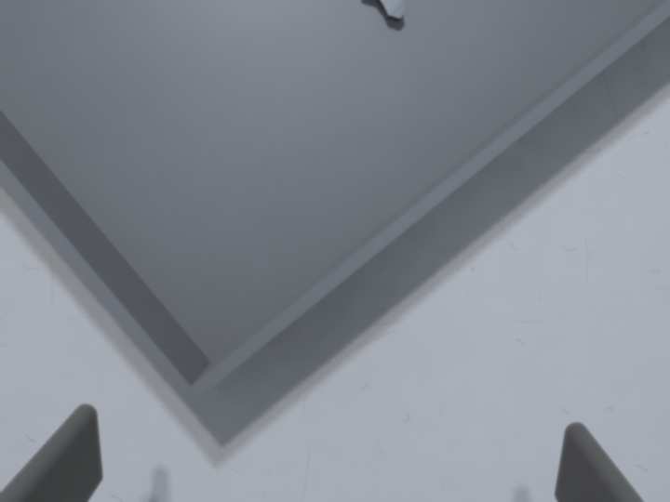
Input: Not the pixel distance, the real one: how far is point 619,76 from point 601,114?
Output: Roughly 13 millimeters in a straight line.
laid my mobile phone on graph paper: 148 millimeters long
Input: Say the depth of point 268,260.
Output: 148 millimeters or so.
